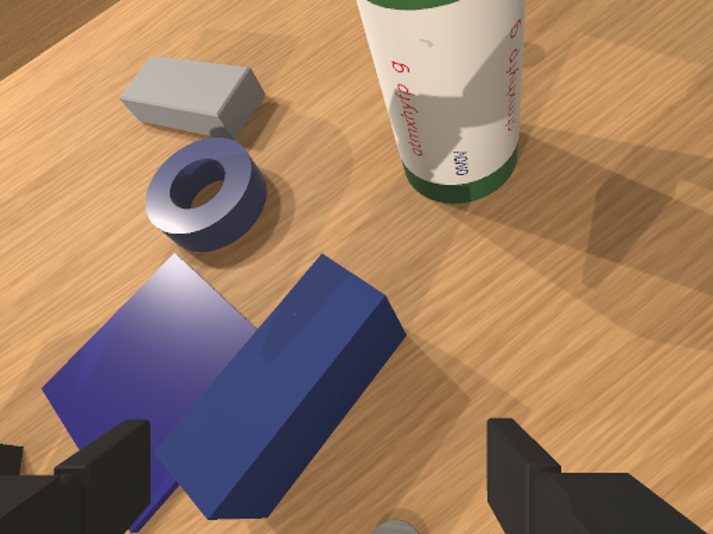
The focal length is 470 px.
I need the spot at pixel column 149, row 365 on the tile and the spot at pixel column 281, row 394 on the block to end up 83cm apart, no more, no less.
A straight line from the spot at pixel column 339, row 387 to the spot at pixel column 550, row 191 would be 12.7cm long.
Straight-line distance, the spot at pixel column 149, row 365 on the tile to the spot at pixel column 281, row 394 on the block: 9.6cm.
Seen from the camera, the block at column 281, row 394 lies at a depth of 15.4cm.
